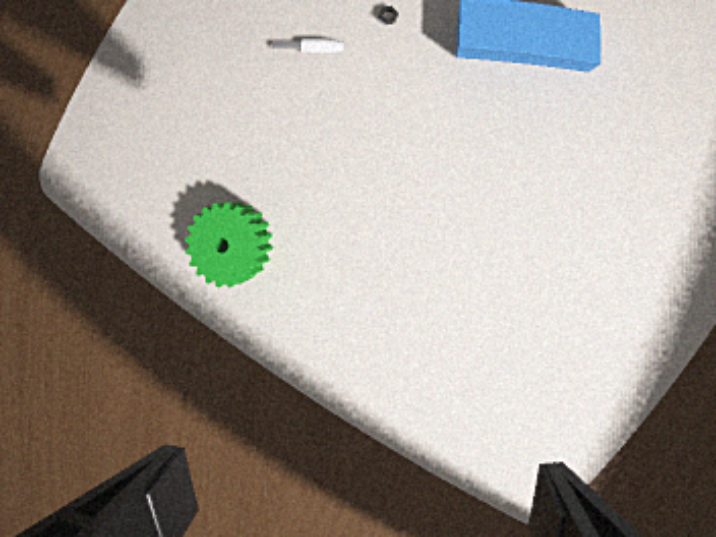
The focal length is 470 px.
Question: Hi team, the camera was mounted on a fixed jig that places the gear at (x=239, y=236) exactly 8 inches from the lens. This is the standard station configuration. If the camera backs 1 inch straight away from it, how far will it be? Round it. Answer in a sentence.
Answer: That comes to 9 inches.

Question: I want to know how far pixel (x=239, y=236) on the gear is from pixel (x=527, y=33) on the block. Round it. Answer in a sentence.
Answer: Taking depth into account, pixel (x=239, y=236) on the gear and pixel (x=527, y=33) on the block are 6 inches apart.

